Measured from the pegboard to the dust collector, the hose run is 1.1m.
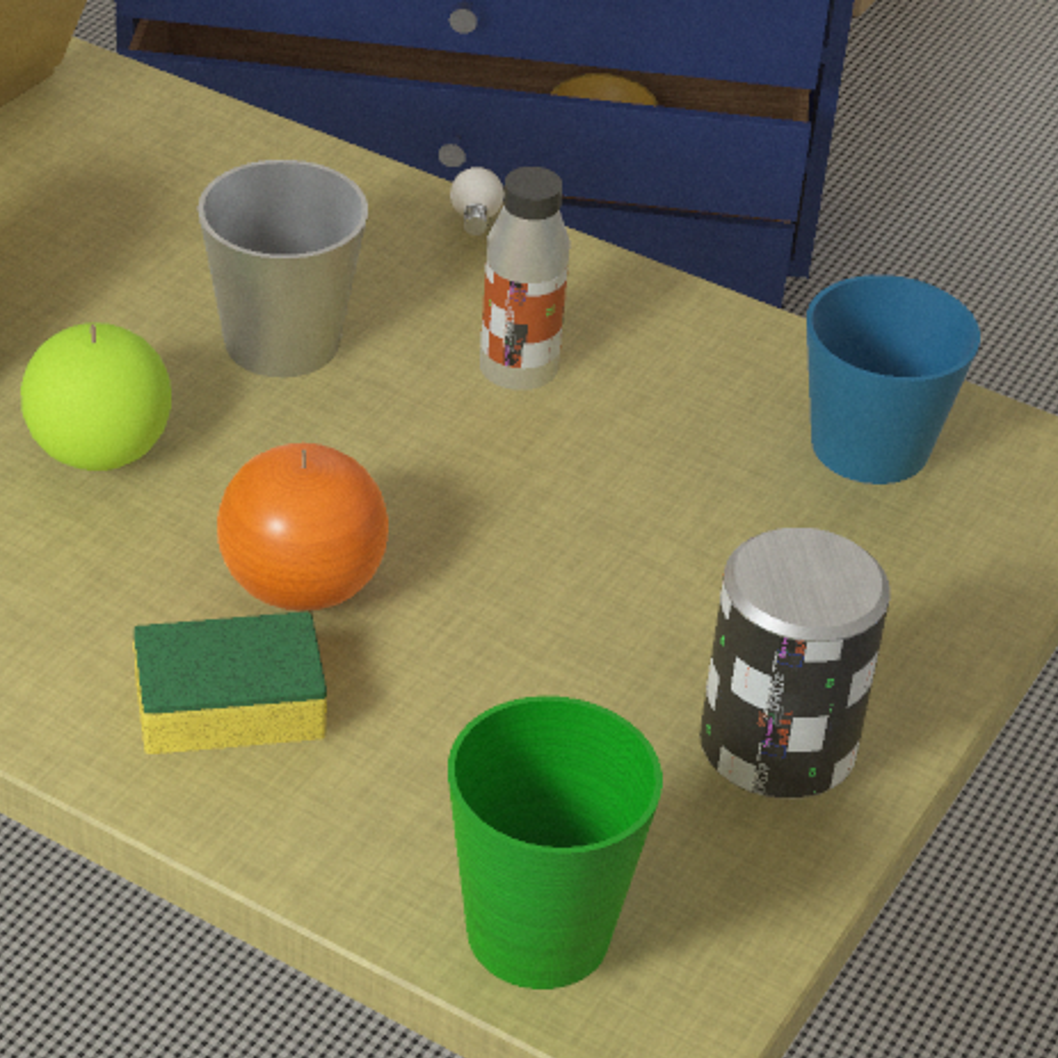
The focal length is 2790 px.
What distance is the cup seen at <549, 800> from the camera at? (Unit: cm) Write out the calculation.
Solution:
True size ≈ 7.8 cm
Opposite edges: (455, 842), (643, 842)
Size in pixels = 643 - 455 = 188 px
Distance = focal length · true size / size in pixels = 2790 · 7.8 / 188 = 115.8 cm
